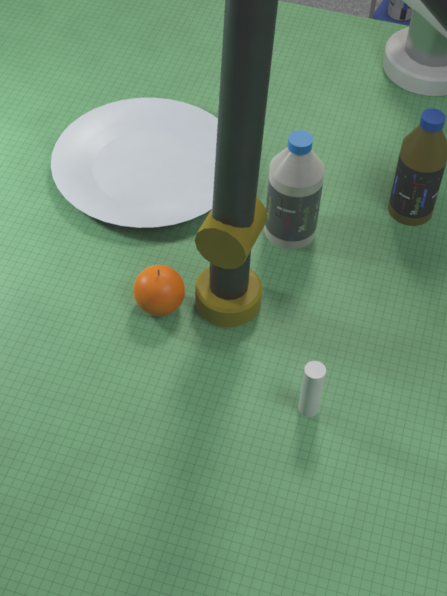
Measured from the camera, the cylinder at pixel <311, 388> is 105.7 centimetres away.
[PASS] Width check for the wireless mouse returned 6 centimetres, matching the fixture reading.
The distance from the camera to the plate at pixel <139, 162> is 135.8 centimetres.
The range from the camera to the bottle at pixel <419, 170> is 122.3 centimetres.
